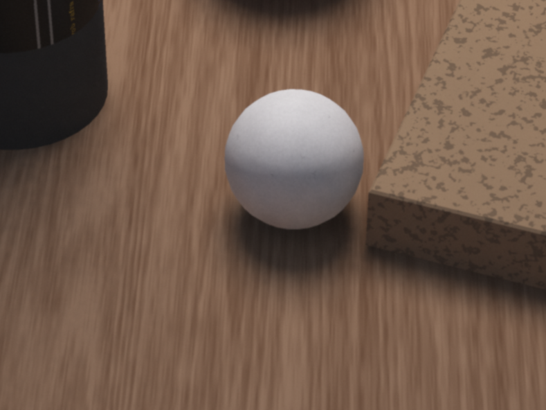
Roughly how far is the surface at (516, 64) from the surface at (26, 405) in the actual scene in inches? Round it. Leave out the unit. 8
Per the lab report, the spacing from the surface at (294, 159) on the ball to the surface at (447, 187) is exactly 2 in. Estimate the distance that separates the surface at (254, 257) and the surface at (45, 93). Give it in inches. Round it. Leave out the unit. 4
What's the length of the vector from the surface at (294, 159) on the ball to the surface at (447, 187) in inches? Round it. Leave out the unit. 2
